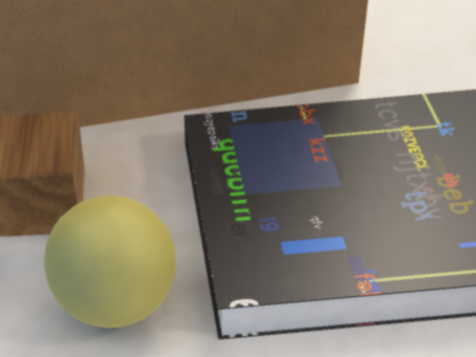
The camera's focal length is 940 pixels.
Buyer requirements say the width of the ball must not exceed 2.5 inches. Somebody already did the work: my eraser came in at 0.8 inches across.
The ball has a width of 2.1 inches.
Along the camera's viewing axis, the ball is 14.9 inches out.
